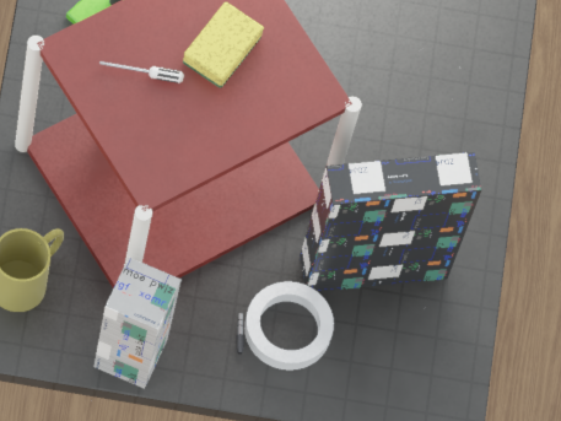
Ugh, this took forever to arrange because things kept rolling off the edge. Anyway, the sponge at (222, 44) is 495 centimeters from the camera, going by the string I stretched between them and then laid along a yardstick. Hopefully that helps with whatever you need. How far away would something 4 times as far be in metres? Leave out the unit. 19.8
